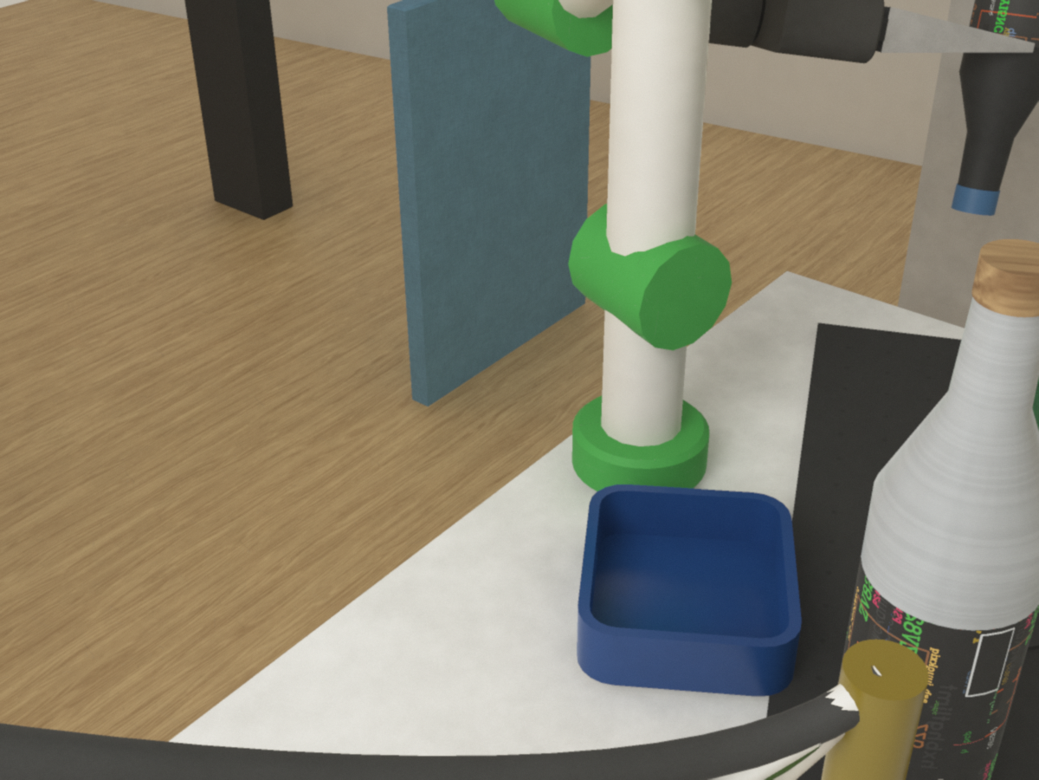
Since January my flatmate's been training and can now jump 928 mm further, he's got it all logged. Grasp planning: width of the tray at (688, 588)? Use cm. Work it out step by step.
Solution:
Distance from the camera ≈ 71.6 cm
Opposite edges: (580, 580), (798, 597)
Span in the image = √((798 − 580)² + (597 − 580)²) = 219 px
Focal length ≈ 1290 px
Actual span = distance from the camera × span in the image ÷ focal length = 71.6 × 219 ÷ 1290 = 12.2 cm
